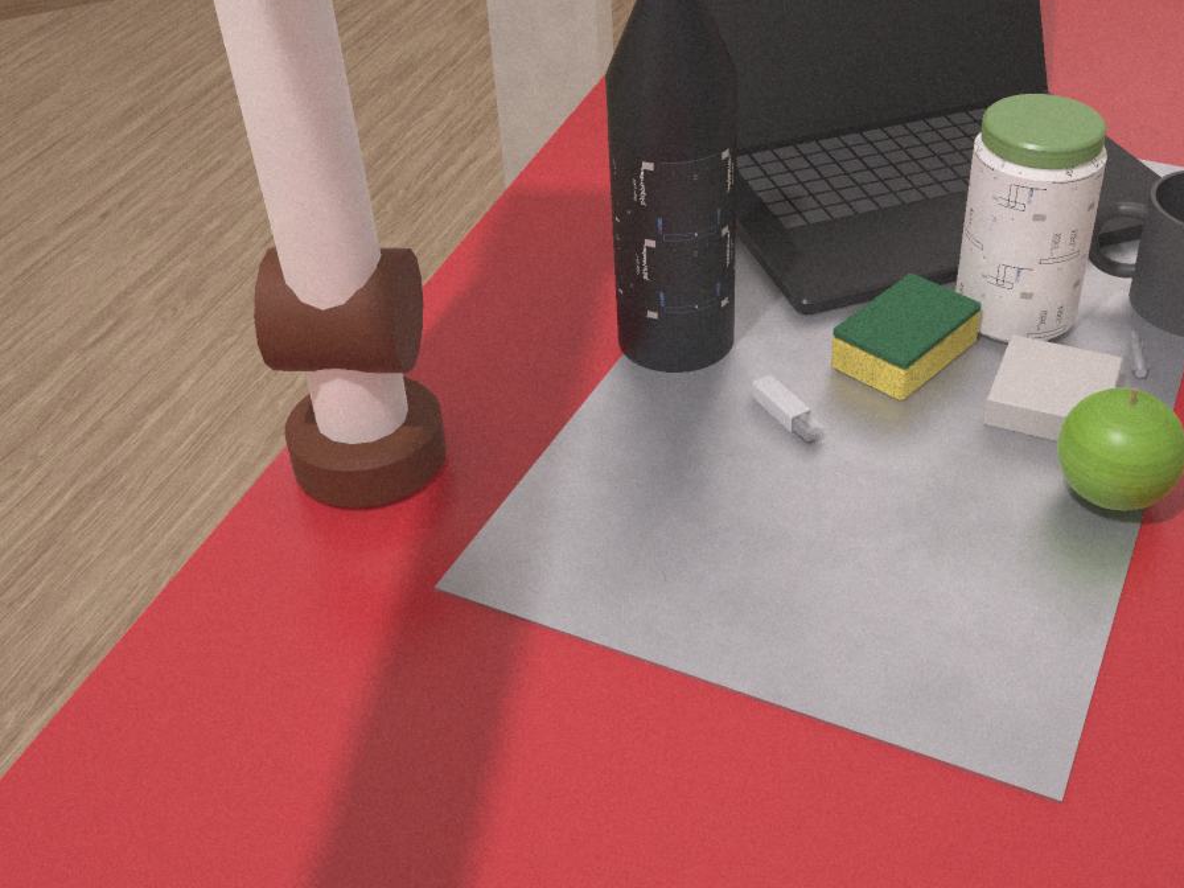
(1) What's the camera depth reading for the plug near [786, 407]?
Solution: It's about 84.8 cm away.
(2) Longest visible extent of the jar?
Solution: I'd say 15.1 cm.
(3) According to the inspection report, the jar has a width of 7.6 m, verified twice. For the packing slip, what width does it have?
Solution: I think there's been a mix-up: it looks like 7.6 cm, not 7.6 m.
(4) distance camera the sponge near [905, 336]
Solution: I'd estimate 87.3 cm.
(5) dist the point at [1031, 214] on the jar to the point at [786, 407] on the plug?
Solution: They're about 18.7 cm apart.
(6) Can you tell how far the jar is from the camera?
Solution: About 85.2 cm.
